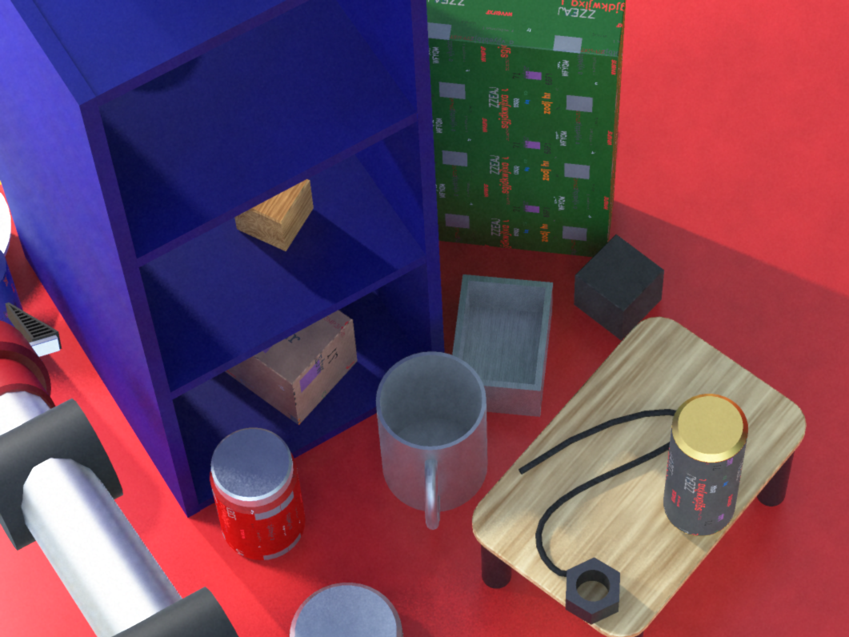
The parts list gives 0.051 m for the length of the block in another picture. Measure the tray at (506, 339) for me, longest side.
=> about 0.11 m
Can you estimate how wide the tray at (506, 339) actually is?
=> about 0.07 m
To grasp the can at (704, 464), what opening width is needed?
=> about 0.05 m
